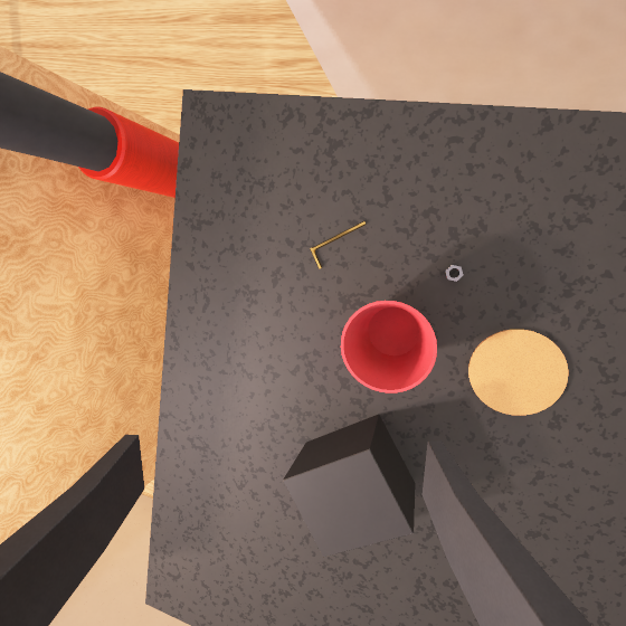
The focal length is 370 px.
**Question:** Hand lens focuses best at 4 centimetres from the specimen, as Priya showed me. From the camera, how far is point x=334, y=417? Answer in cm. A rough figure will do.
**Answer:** around 46 centimetres

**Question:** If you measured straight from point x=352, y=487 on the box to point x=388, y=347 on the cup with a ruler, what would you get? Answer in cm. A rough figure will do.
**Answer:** around 16 centimetres

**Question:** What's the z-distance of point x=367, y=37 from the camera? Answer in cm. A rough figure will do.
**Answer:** around 76 centimetres

